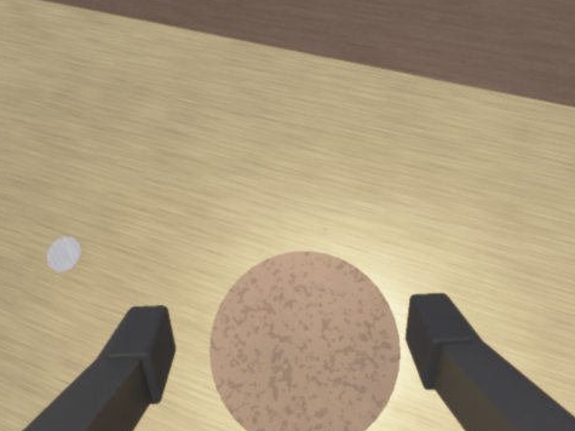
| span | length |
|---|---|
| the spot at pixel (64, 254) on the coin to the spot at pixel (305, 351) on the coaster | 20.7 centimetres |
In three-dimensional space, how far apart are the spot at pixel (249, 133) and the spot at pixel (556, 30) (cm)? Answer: 150.9 centimetres.
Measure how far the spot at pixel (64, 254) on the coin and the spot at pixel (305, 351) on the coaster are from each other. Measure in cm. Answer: 20.7 centimetres.
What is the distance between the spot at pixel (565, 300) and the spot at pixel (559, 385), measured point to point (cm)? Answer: 5.5 centimetres.
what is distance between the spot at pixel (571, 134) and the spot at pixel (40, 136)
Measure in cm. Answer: 44.1 centimetres.
